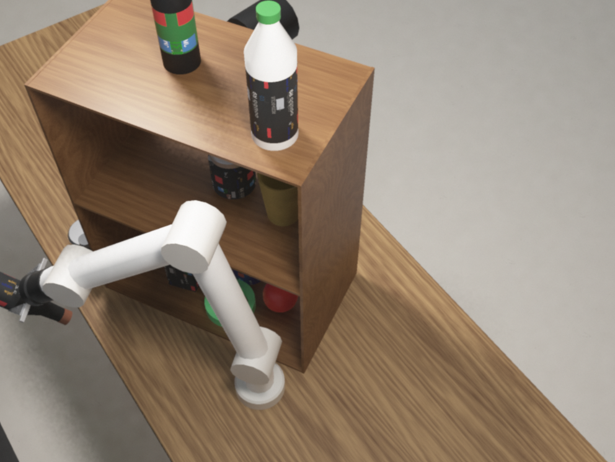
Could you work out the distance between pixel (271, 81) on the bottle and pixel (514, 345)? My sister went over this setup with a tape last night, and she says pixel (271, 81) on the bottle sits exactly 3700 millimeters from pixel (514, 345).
3700 millimeters.
